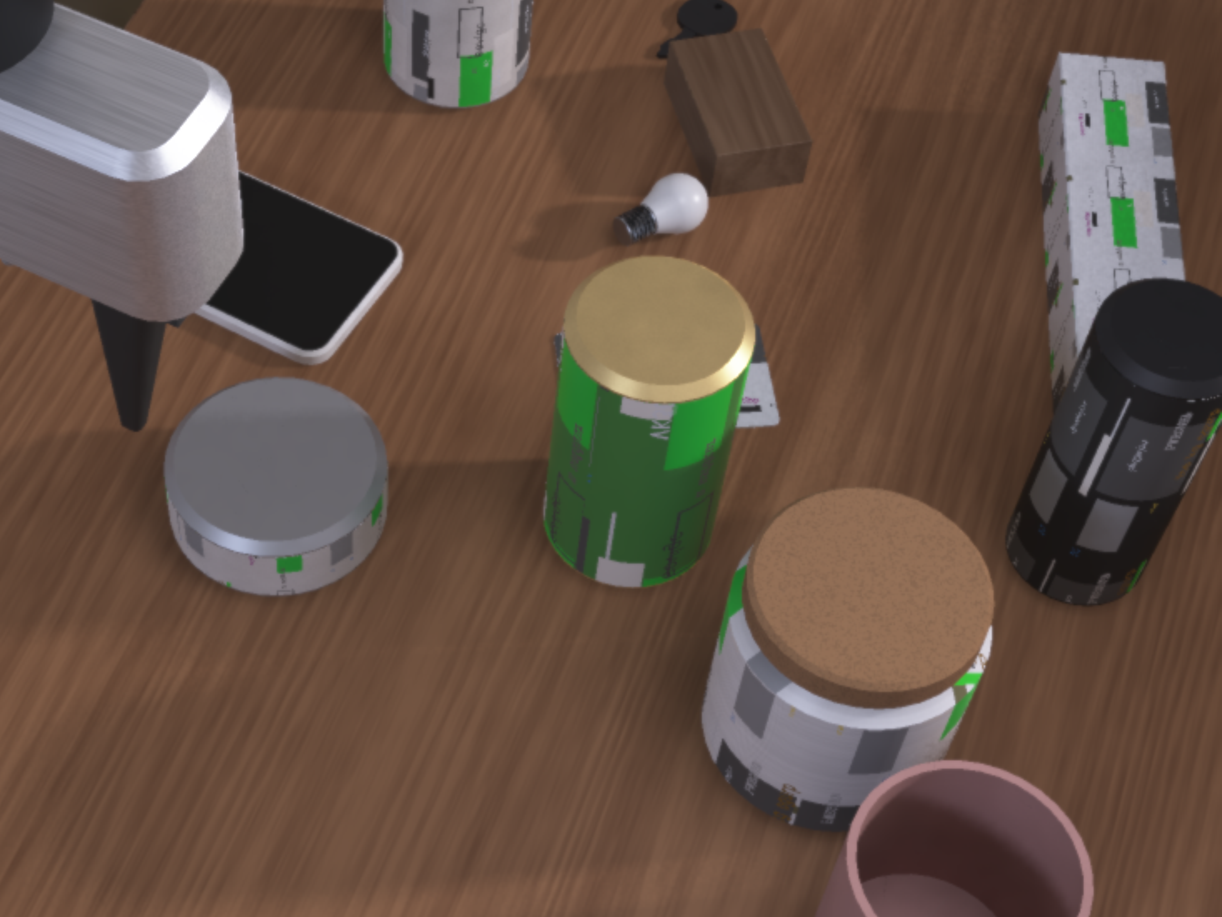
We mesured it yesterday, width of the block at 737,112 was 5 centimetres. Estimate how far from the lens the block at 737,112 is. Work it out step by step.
Actual size = 5.0 cm (given)
Edge pixels: (683, 133), (789, 91)
Size in the image = √((789 - 683)² + (133 - 91)²) = 114 px
Focal length ≈ 2140 px
Depth = focal length · actual size / size in the image = 2140 · 5.0 / 114 = 93.9 cm
